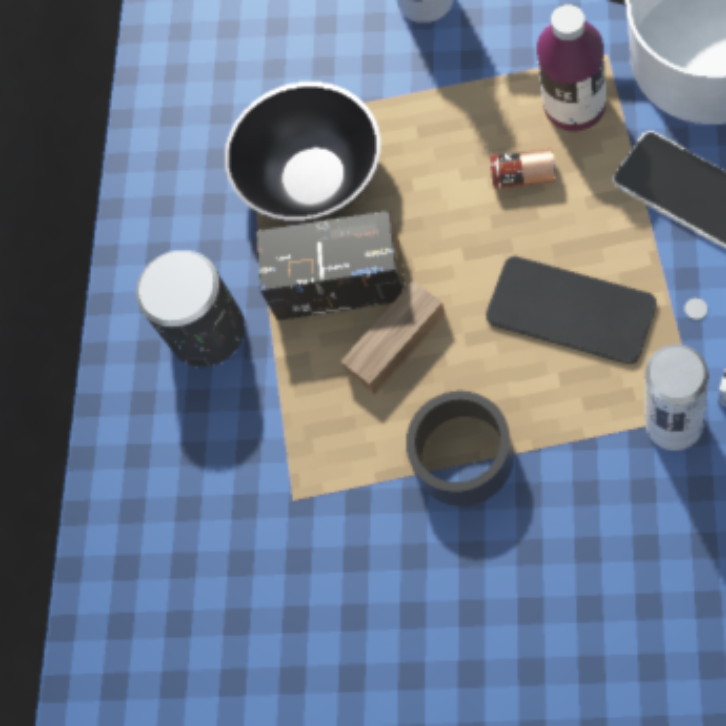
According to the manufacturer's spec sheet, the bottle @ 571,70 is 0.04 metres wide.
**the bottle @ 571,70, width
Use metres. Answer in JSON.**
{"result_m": 0.04}

